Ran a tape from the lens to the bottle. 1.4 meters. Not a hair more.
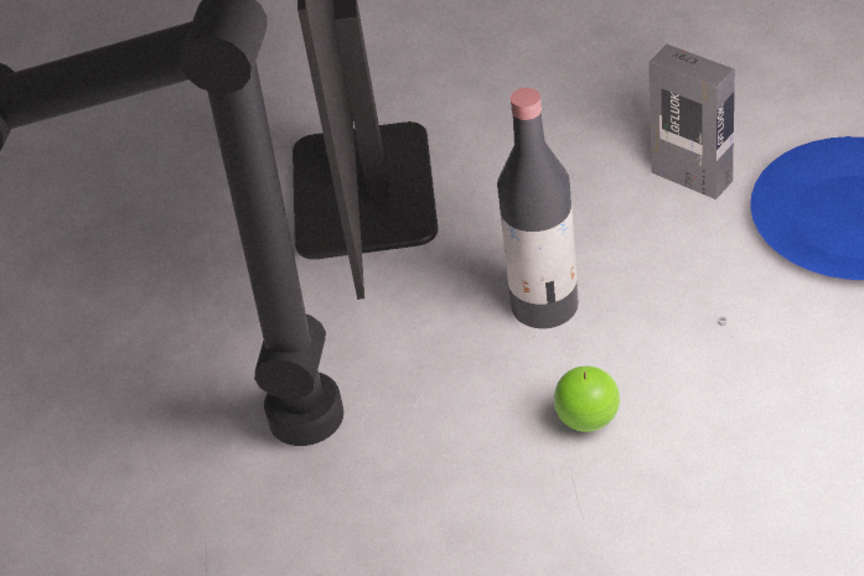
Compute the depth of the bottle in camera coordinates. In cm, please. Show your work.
Distance from the camera ≈ 140.0 cm (as stated)
Answer: 140.0 cm
